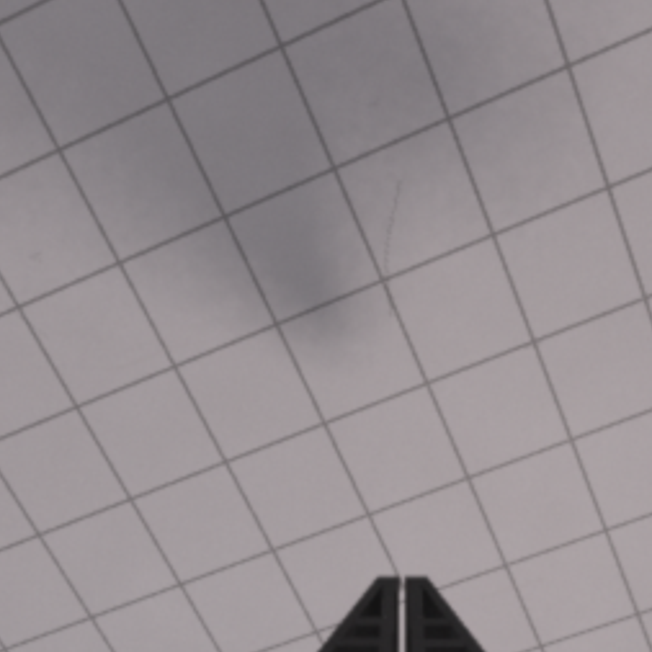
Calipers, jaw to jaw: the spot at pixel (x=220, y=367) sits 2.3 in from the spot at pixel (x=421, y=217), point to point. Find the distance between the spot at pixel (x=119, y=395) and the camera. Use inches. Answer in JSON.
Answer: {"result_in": 9.2}
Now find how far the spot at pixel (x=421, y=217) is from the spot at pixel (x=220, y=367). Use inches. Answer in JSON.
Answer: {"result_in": 2.3}
